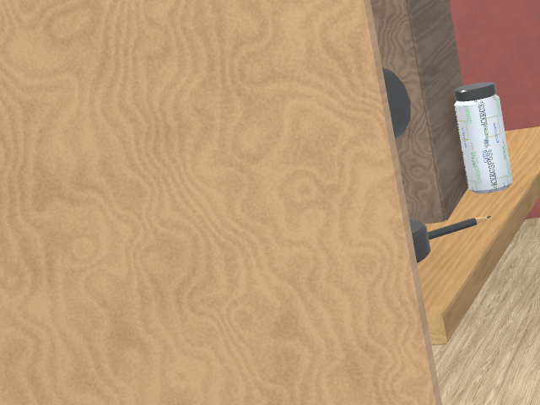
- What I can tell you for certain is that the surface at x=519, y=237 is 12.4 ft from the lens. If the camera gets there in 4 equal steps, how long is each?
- Going by the figure you gave, it's 3.1 ft.
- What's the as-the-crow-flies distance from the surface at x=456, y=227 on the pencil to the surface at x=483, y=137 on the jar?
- Straight line: 0.6 ft.
